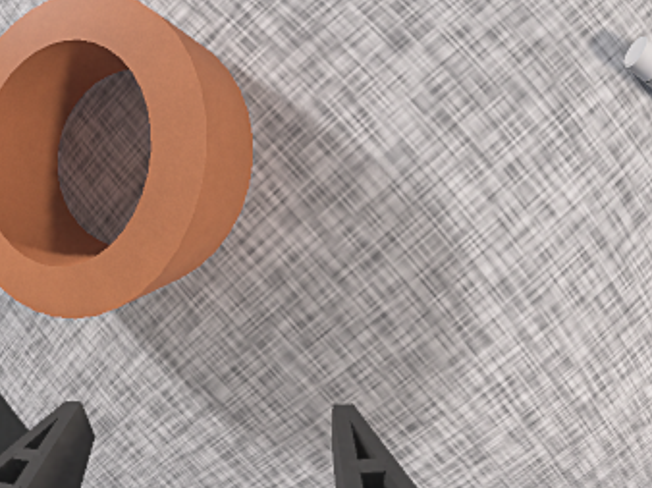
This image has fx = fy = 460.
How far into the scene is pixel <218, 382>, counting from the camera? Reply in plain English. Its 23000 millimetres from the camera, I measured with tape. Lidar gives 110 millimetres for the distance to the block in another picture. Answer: 23000 millimetres can't be right. It looks like about 186 millimetres.
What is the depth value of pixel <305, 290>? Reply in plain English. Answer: Maybe 176 millimetres.
